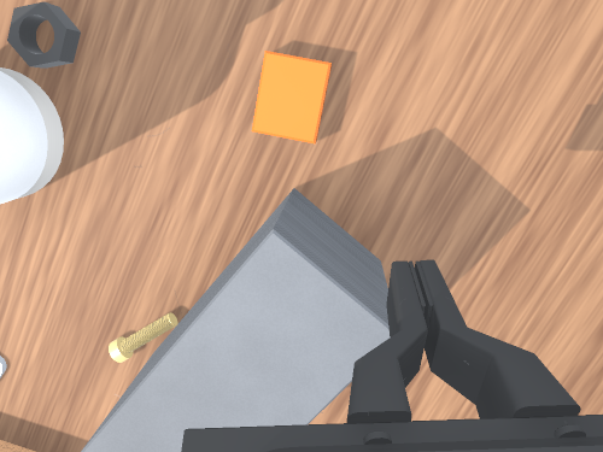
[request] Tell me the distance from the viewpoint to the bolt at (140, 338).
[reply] Roughly 26.7 cm
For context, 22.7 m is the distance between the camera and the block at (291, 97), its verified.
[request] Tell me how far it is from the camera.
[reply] About 22.7 cm, going by the photo. Is 22.7 m a typo?
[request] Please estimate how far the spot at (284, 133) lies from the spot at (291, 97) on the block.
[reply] Roughly 1.6 cm
